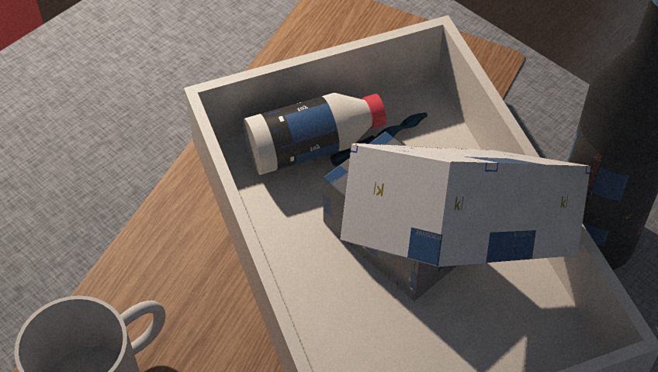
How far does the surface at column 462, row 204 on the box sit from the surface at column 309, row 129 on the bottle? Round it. I get 27 centimetres.
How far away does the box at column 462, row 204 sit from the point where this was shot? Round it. Depth: 70 centimetres.
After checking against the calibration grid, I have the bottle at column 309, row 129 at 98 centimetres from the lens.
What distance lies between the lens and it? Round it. 98 centimetres from the camera.
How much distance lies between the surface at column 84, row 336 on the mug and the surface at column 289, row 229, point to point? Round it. I get 21 centimetres.
